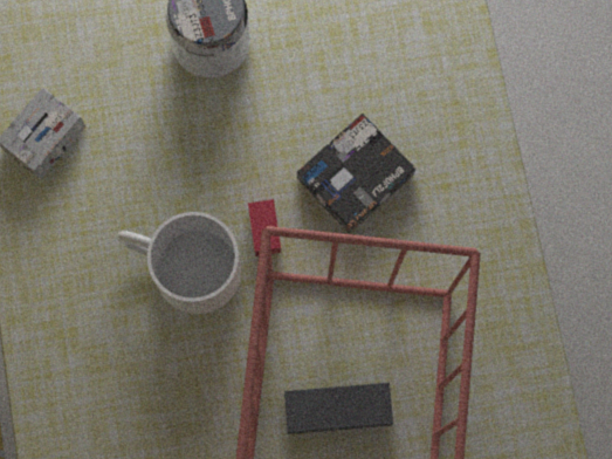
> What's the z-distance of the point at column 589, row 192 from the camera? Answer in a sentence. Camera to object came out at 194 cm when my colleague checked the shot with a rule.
The camera is separated from the point at column 589, row 192 by 194 cm.
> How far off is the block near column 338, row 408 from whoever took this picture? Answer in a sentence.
The distance between the lens and the block near column 338, row 408 is 123 cm.
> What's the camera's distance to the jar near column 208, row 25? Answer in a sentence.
The depth of the jar near column 208, row 25 is 124 cm.
